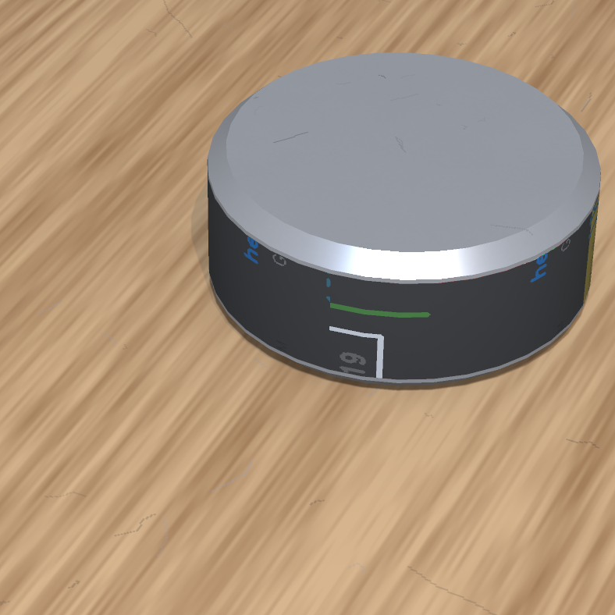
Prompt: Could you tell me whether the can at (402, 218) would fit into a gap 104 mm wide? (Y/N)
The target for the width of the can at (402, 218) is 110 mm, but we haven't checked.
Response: Y

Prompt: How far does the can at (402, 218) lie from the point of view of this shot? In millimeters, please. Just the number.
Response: 529

